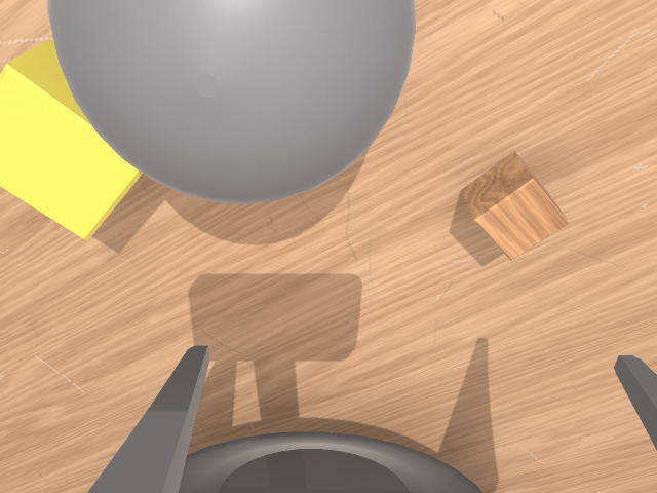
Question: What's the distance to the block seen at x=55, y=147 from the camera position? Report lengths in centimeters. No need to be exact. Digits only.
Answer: 13

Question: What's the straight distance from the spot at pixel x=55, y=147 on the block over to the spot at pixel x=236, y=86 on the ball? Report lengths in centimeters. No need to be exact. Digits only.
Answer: 7

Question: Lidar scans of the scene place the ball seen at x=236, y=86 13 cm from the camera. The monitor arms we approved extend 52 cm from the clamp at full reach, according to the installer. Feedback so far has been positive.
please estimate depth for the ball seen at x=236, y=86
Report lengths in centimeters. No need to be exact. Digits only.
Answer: 13

